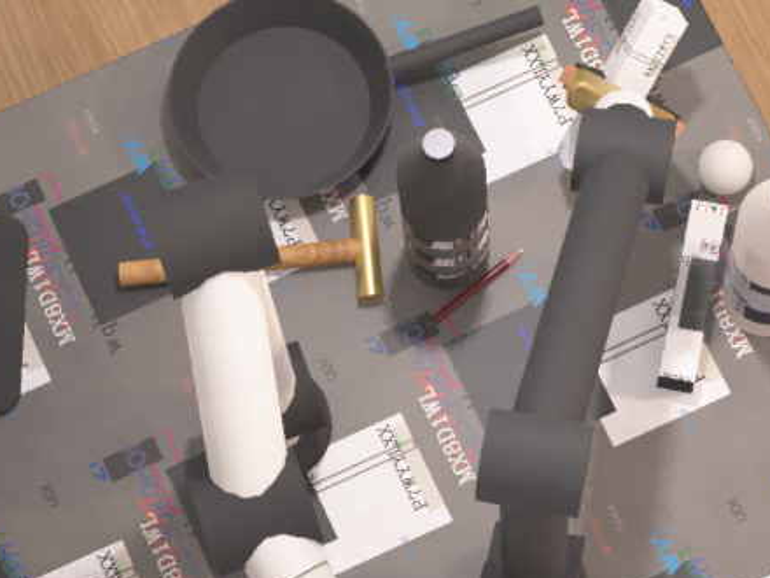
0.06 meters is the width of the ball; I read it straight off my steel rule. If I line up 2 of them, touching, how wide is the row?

Going by the figure you gave, it's 0.12 meters.

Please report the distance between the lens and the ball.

That's 3.36 meters.

